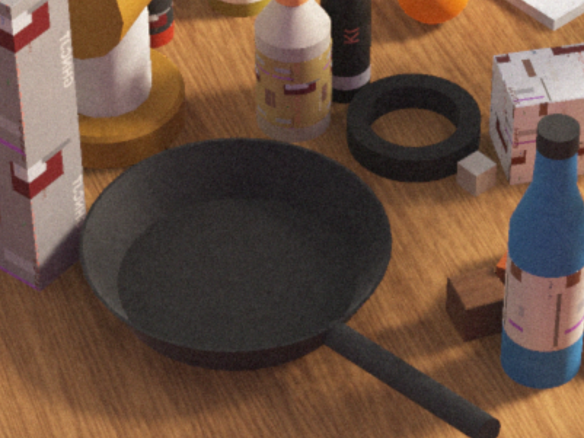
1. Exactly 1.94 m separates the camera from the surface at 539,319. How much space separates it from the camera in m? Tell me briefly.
The answer is 1.94 m.
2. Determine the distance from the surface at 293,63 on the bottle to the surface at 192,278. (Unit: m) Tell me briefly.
I get 0.2 m.
